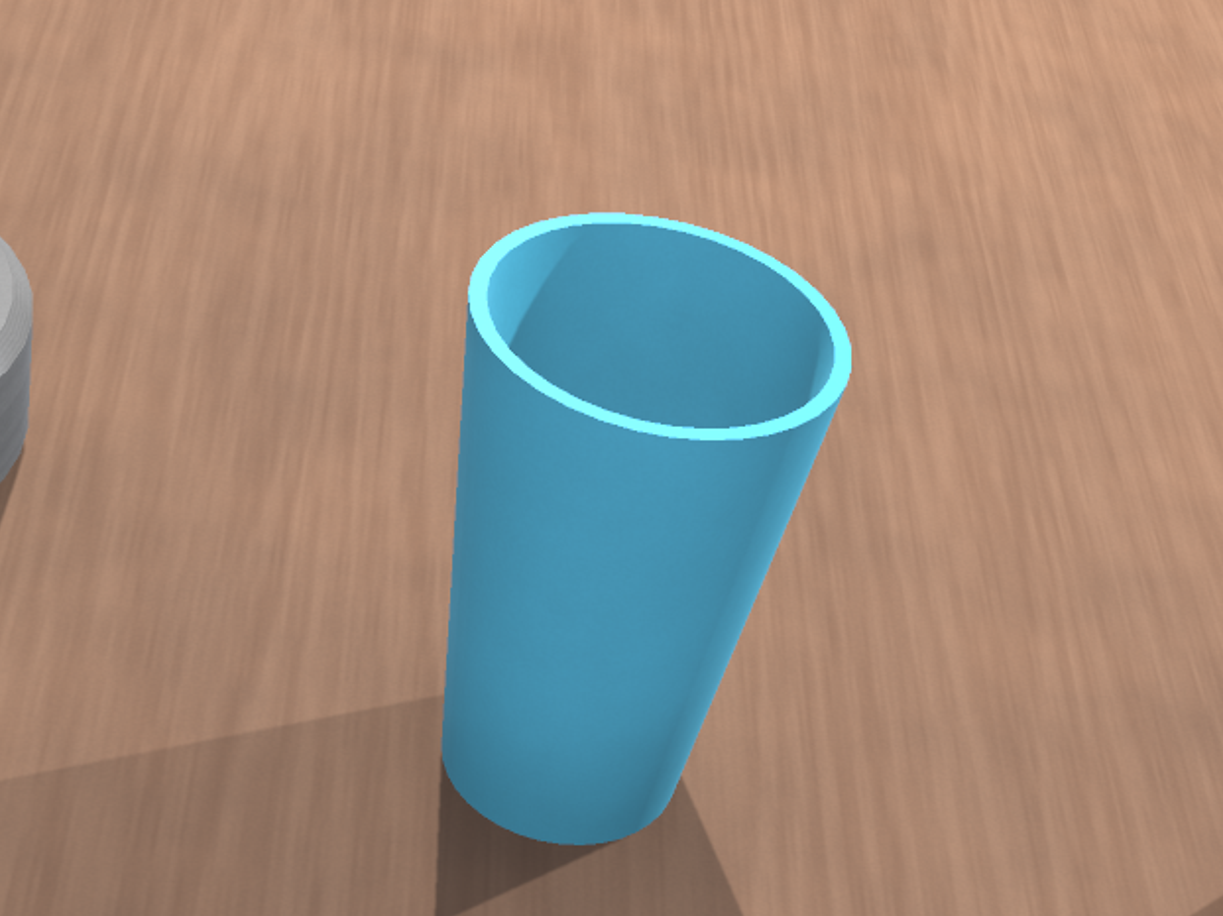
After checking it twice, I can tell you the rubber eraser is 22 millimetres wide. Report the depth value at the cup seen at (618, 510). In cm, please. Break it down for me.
Actual size: about 5.6 cm
Opposite edges: (454, 521), (780, 540)
Apparent size = sqrt((780 - 454)^2 + (540 - 521)^2) = 327 px
Focal length: about 2510 px
Depth = focal length * actual size / apparent size = 2510 * 5.6 / 327 = 43.0 cm
